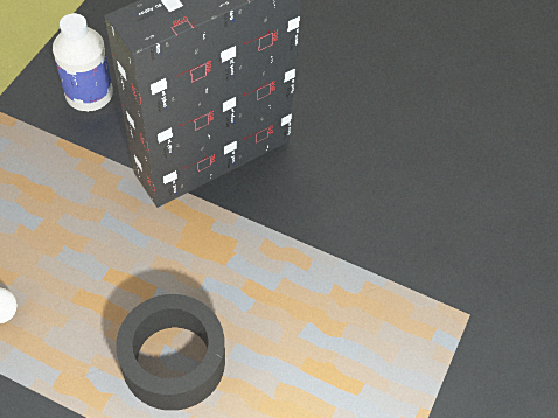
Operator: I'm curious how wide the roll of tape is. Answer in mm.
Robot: 107
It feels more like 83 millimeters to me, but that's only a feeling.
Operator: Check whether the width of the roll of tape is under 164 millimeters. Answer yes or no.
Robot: Yes
